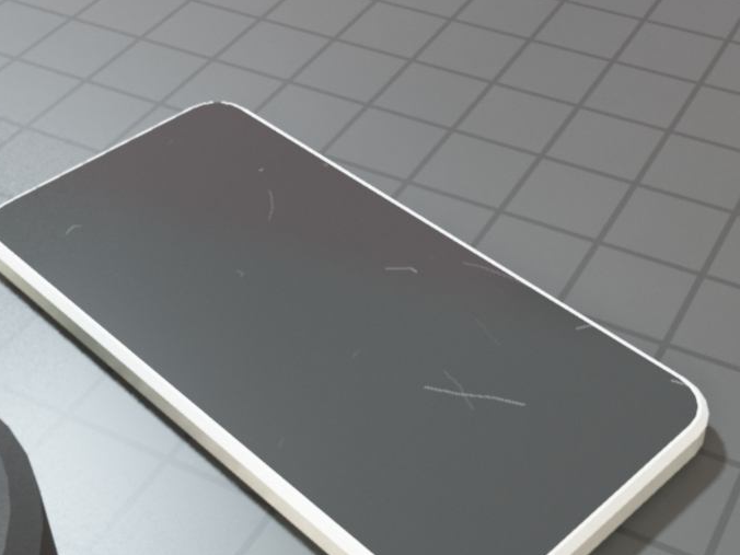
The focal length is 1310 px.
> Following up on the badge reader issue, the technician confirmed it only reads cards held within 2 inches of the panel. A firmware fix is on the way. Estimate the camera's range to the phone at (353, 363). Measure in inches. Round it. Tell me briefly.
Measured from the camera, the phone at (353, 363) is 10 inches away.
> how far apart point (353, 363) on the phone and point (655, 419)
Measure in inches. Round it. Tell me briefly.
From point (353, 363) on the phone to point (655, 419) it is 2 inches.
